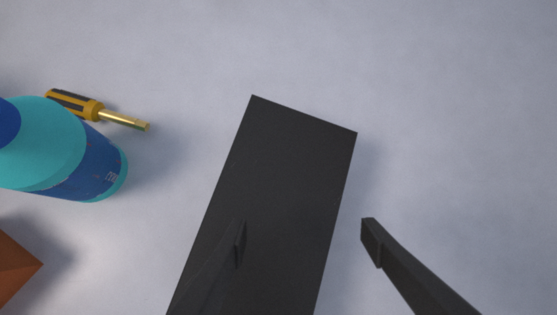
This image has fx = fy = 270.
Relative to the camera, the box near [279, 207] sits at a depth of 18 cm.
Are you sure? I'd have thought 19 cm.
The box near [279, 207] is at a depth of 18 cm.
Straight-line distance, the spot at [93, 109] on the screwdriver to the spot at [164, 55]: 9 cm.
